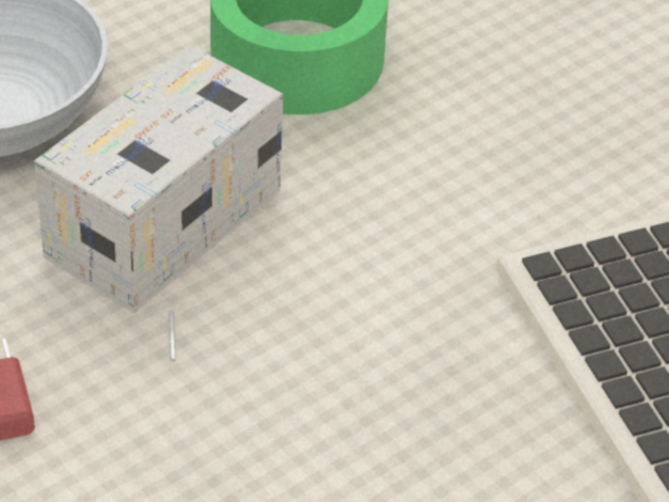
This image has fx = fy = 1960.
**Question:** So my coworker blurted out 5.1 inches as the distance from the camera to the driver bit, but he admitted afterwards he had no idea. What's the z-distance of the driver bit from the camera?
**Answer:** 40.9 inches

